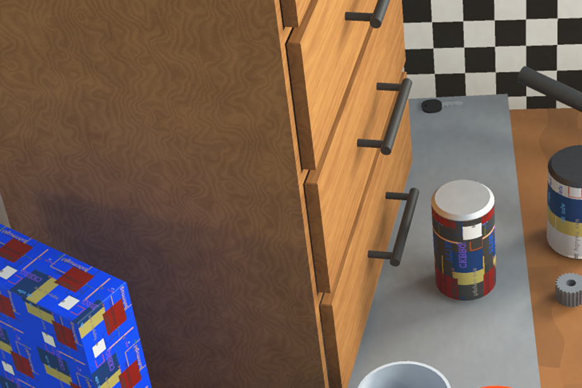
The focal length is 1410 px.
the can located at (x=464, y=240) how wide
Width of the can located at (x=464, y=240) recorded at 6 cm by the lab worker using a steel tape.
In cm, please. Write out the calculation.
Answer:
Real span = 6.0 cm (as stated)
Answer: 6.0 cm
